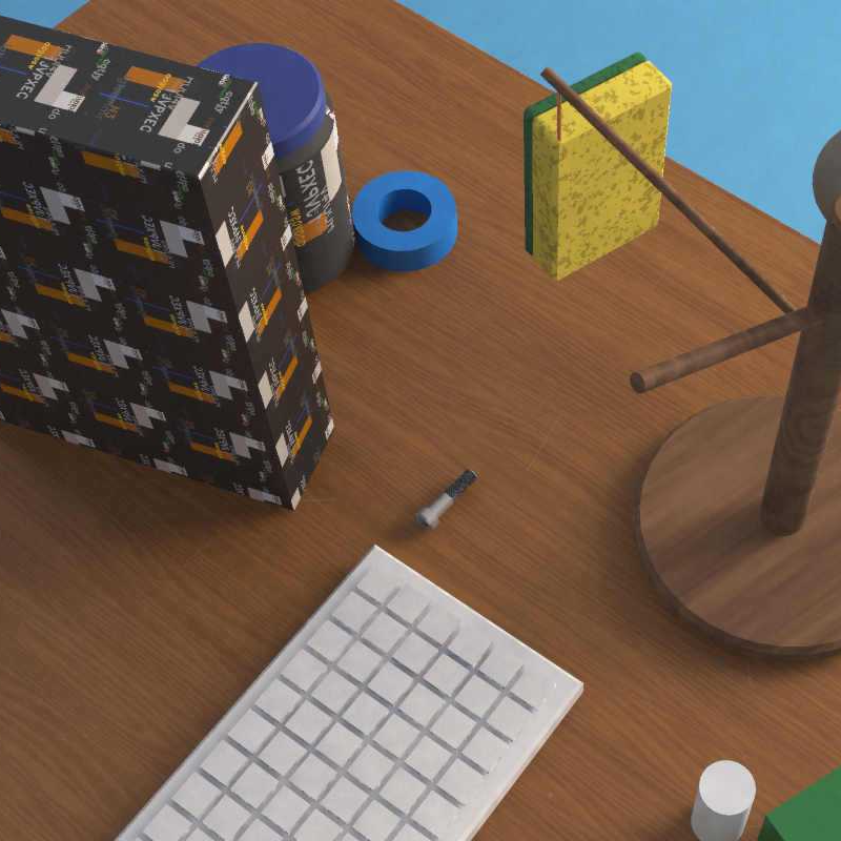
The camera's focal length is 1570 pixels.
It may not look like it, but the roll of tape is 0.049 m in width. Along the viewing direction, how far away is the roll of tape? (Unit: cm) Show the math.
Actual size = 4.9 cm (your figure)
Edge pixels: (353, 220), (456, 220)
Size in the image = 456 − 353 = 103 px
Depth = focal length × actual size / size in the image = 1570 × 4.9 / 103 = 74.7 cm
